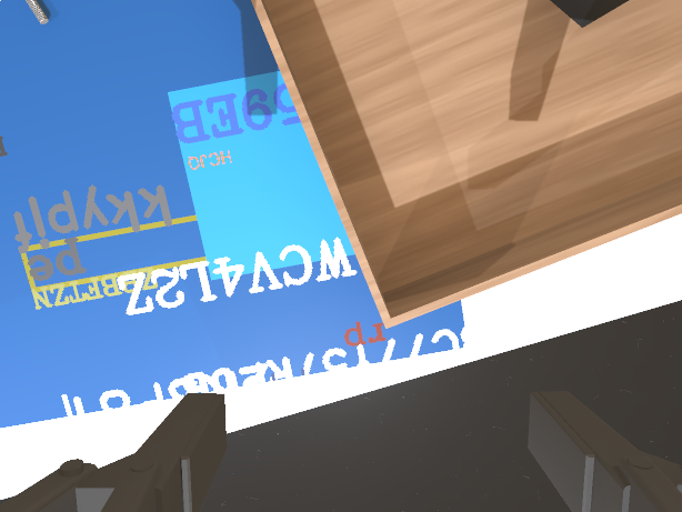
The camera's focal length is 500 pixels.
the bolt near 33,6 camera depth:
23 cm.
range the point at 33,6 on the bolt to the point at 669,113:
29 cm.
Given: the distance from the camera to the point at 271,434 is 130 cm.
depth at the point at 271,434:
130 cm.
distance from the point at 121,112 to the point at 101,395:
15 cm.
